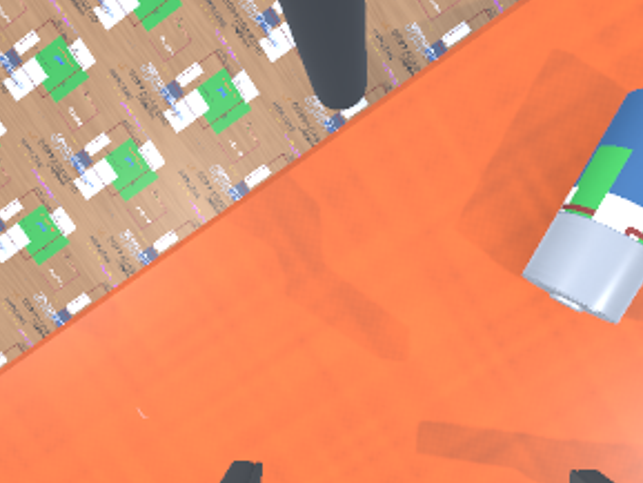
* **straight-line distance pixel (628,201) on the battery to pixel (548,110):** 37 mm
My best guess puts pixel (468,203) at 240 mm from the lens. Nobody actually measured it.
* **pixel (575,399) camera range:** 156 mm
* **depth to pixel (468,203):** 159 mm
